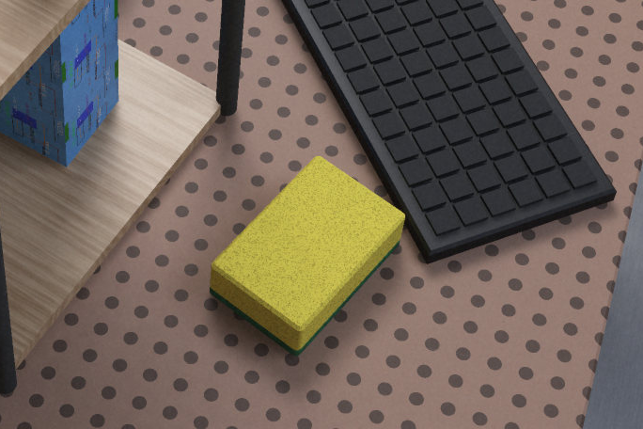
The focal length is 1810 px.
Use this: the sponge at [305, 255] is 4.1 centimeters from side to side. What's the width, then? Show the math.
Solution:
Physical size = 4.1 cm (given)
So the width is 4.1 cm.
